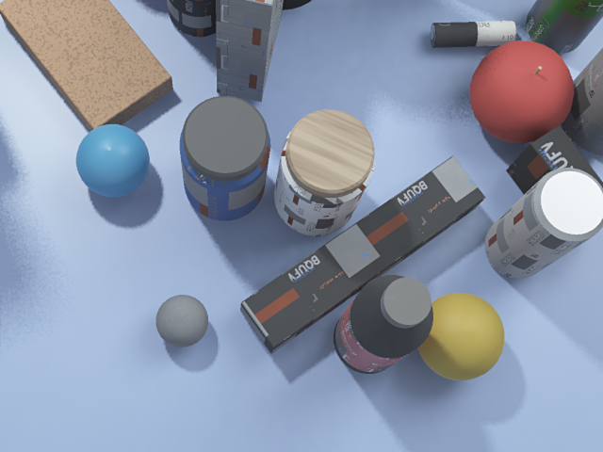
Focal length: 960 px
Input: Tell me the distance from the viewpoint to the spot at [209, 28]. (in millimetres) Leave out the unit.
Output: 795
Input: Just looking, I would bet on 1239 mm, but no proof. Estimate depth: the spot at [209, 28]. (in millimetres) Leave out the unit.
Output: 795
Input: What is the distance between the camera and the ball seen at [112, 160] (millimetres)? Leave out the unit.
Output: 719
